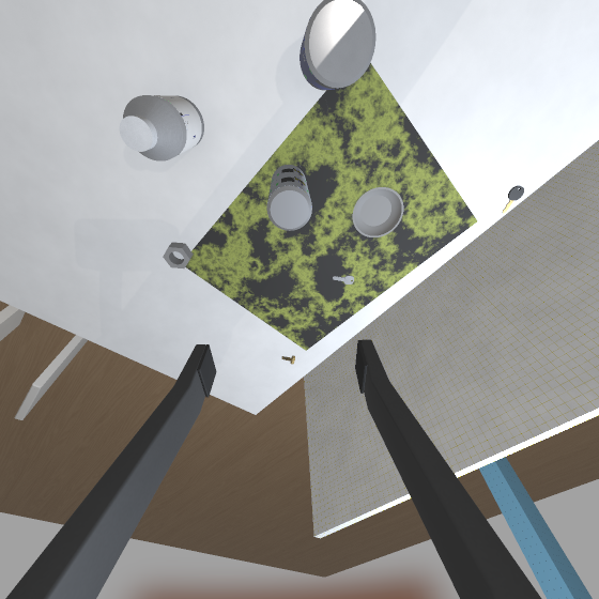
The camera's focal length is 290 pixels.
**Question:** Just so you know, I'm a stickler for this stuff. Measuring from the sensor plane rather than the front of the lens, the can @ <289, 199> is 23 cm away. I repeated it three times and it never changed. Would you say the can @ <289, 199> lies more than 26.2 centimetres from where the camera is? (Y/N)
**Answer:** N

